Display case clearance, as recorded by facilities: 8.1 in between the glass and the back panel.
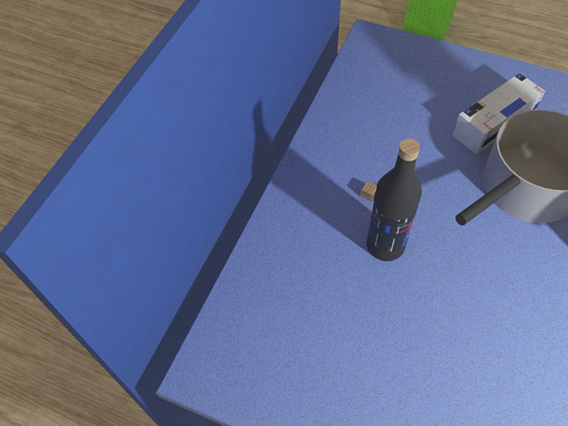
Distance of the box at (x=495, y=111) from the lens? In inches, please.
~47.5 in
